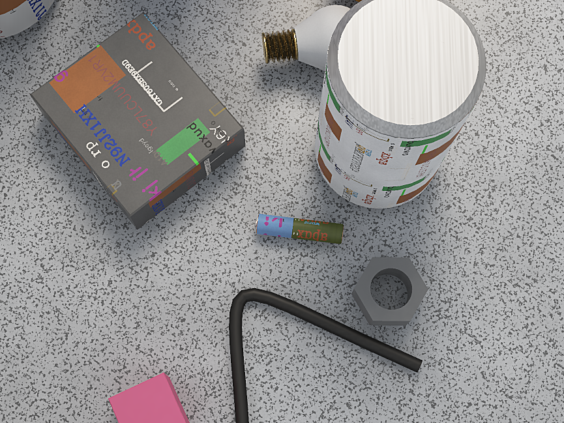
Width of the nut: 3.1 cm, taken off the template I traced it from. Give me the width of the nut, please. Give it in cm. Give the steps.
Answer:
Real span = 3.1 cm, as given
There's nothing to calculate: the width is 3.1 cm.
